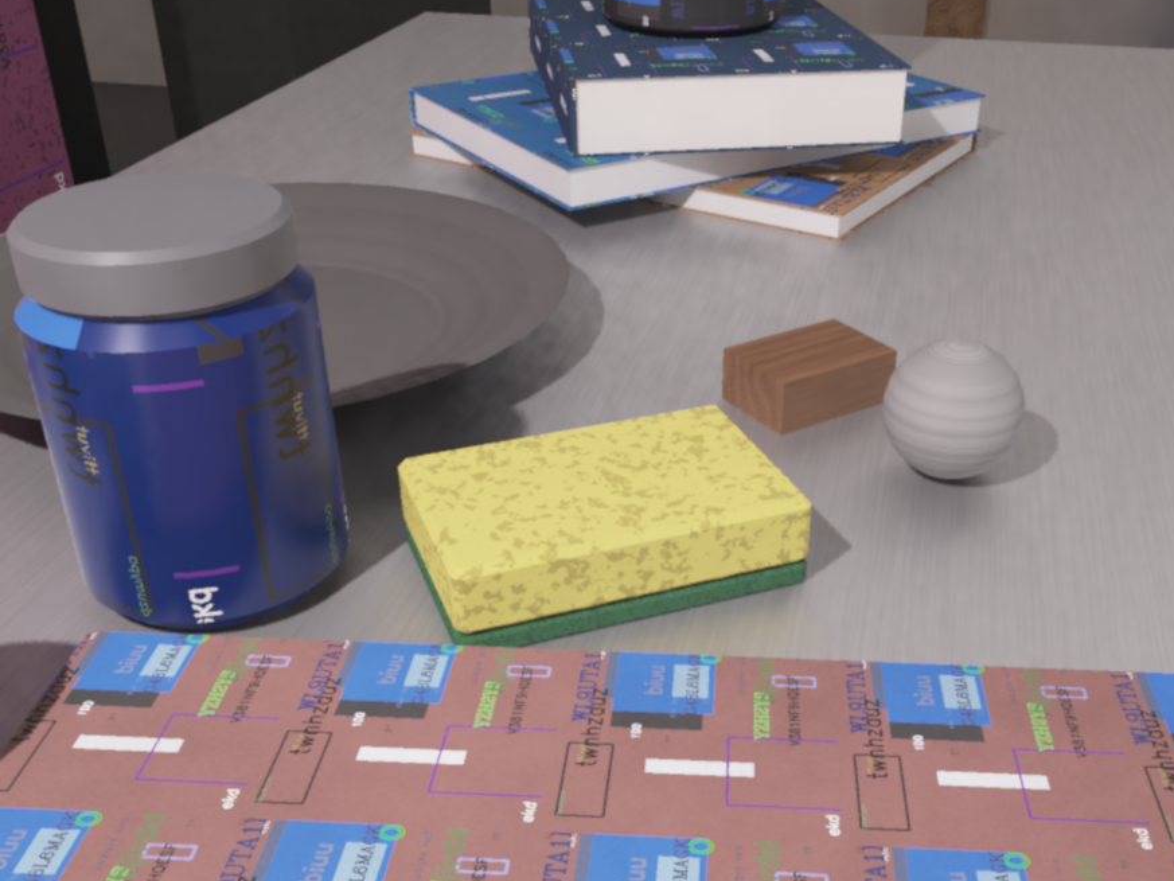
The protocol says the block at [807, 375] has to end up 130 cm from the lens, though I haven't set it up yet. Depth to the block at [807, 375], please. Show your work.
Physical span ≈ 5.6 cm
Opposite edges: (724, 399), (896, 352)
Span in pixels = √((896 − 724)² + (399 − 352)²) = 178 px
Focal length ≈ 1340 px
Depth = focal length × physical span / span in pixels = 1340 × 5.6 / 178 = 42.2 cm
